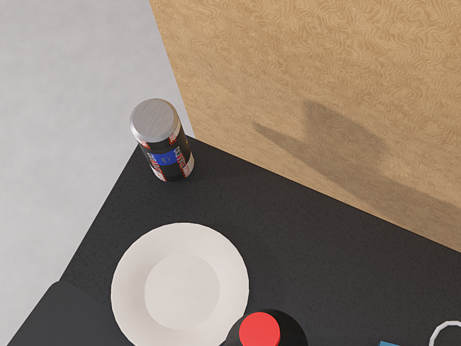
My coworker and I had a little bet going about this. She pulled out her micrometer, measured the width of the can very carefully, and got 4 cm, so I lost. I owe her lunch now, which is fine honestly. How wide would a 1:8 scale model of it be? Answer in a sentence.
It works out to 0.5 cm.
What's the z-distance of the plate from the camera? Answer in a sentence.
That's 65.1 cm.
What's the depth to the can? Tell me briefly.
59.5 cm from the camera.
